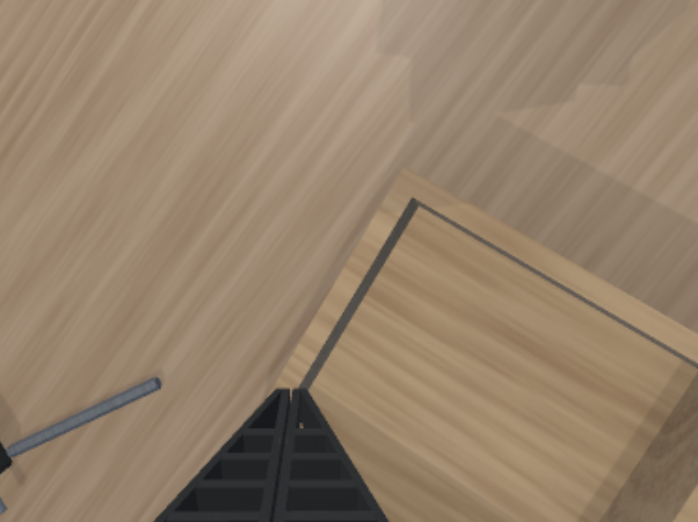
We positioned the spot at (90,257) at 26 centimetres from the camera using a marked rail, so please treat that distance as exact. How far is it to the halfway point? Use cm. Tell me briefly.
It works out to 13 centimetres.
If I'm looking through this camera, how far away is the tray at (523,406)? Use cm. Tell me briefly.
It's 22.5 centimetres away.
